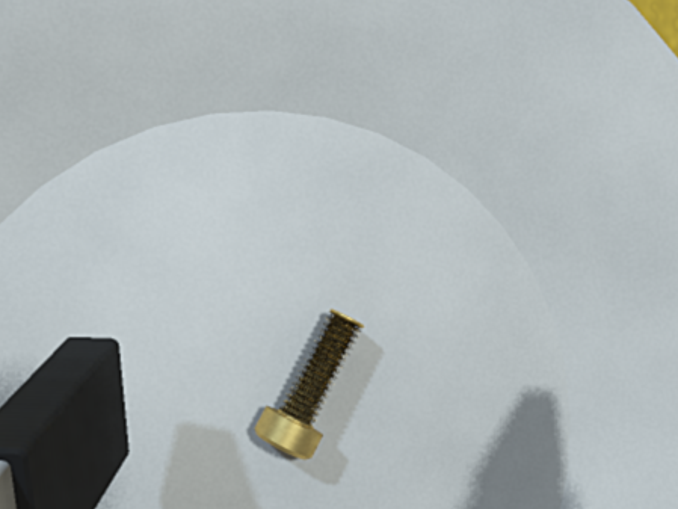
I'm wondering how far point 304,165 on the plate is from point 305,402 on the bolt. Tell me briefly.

Somewhere around 47 mm.

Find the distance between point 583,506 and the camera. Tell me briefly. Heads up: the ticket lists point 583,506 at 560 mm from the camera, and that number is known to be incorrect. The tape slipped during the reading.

Maybe 182 mm.

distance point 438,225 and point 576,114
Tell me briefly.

Approximately 38 mm.

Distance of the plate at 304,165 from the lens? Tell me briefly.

Roughly 167 mm.

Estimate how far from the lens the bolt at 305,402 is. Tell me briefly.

158 mm.

